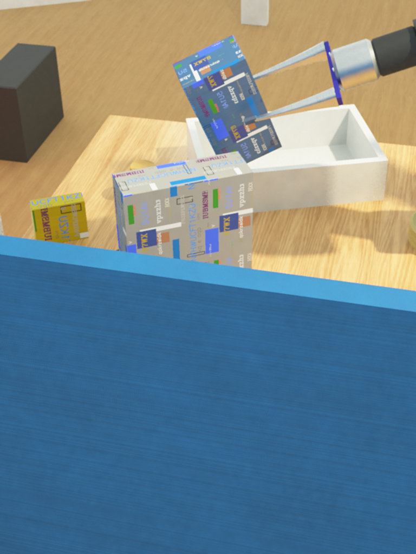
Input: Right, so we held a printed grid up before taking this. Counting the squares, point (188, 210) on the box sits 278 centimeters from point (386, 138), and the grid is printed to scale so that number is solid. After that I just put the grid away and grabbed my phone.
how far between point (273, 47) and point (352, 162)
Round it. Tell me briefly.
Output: 322 centimeters
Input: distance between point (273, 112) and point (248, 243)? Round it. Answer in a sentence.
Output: I get 22 centimeters.
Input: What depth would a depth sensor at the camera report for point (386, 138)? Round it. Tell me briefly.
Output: 405 centimeters.
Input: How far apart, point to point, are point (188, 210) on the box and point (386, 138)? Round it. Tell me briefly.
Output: 278 centimeters
